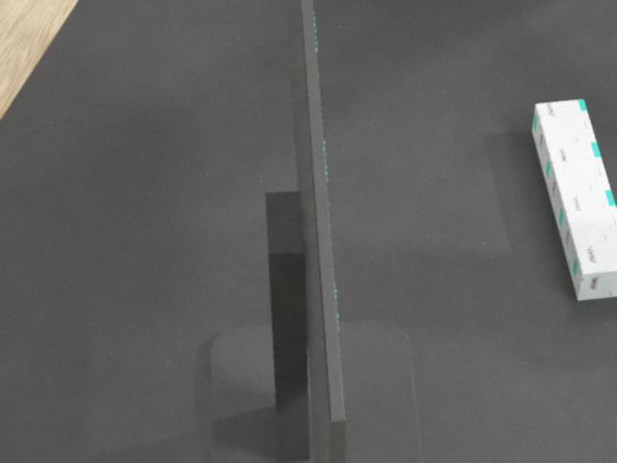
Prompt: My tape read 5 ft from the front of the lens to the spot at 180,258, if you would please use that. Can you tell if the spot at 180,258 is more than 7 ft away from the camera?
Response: No.

